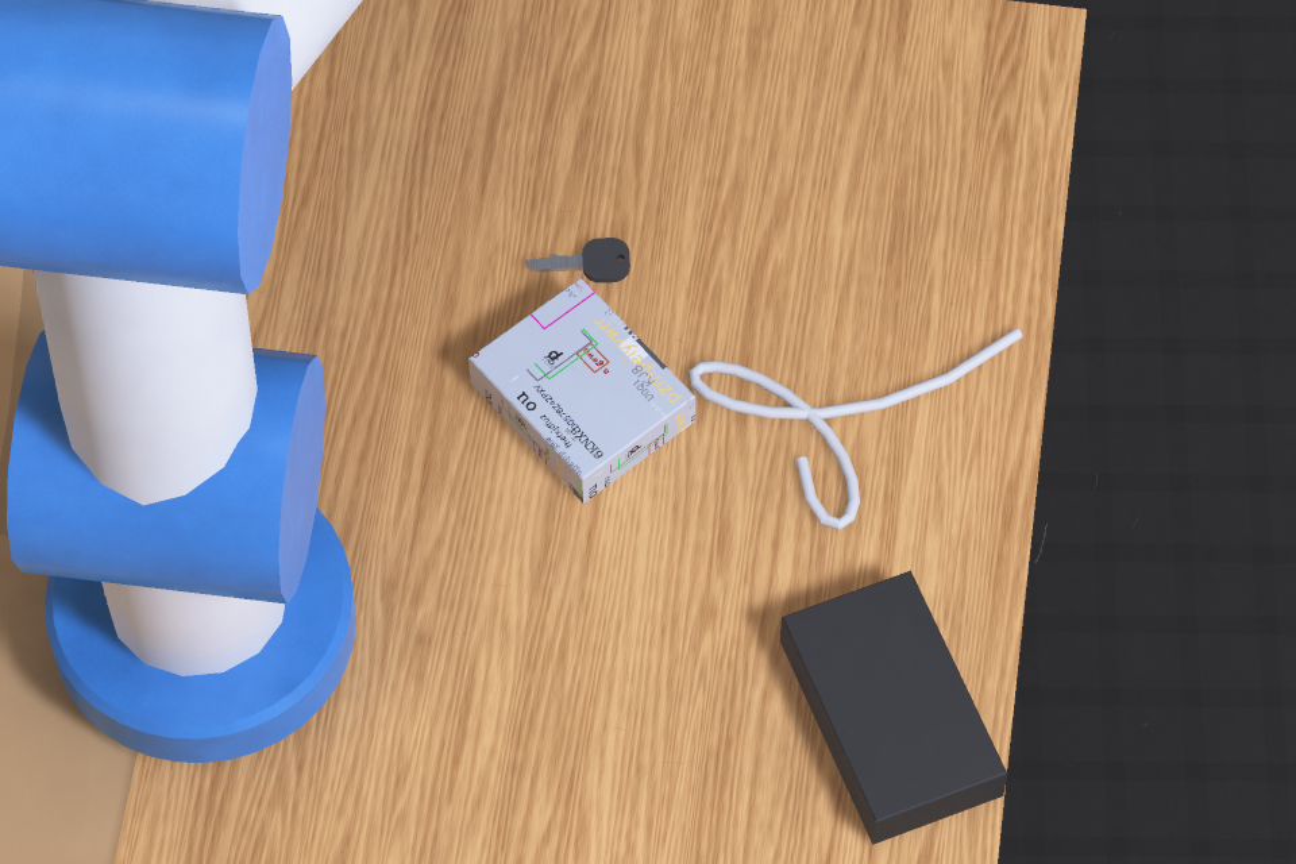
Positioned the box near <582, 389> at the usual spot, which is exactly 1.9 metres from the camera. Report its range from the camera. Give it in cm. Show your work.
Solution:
Depth = 190.0 cm (as stated)
No estimate is needed, so the answer is 190.0 cm.
